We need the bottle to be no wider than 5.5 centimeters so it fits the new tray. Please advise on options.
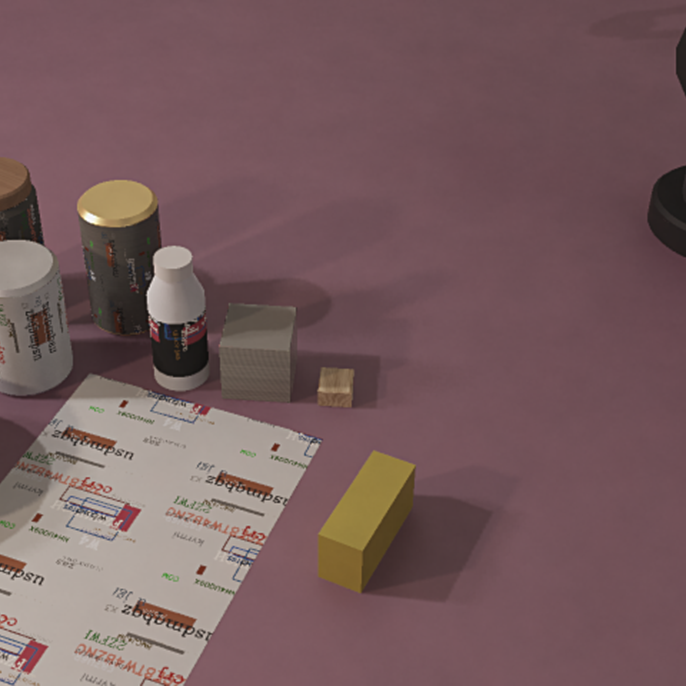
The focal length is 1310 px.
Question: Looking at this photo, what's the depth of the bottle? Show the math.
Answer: Real span ≈ 4.4 cm
Endpoints: (149, 321), (204, 315)
Span in the image = √((204 − 149)² + (321 − 315)²) = 55 px
Depth = focal length × real span ÷ span in the image = 1310 × 4.4 ÷ 55 = 104.8 cm
